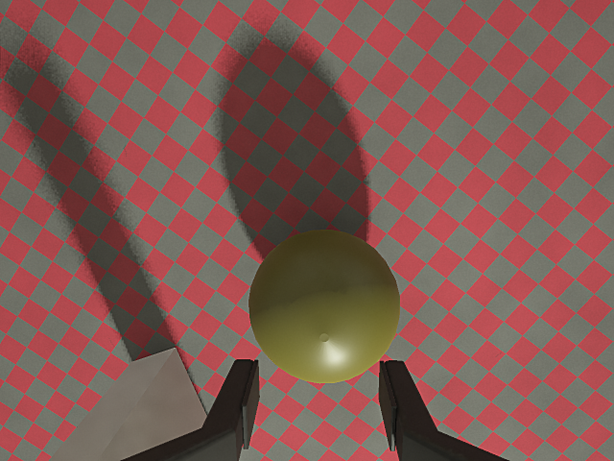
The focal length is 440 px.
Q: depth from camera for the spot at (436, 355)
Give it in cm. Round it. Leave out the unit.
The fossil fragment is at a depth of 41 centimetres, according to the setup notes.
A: 24
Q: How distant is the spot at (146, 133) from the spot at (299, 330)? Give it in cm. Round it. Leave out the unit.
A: 13
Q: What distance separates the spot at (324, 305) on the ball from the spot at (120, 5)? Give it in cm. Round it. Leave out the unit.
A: 17
